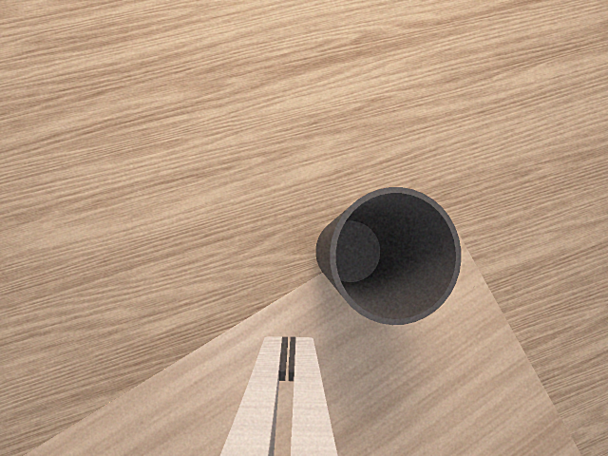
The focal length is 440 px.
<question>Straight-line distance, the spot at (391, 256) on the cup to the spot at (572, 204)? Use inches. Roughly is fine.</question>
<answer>6 inches</answer>
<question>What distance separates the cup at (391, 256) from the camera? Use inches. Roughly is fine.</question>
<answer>12 inches</answer>
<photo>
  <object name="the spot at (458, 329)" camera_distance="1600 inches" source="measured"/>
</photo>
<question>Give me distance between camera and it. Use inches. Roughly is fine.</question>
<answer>1600 inches can't be right. It looks like about 13 inches.</answer>
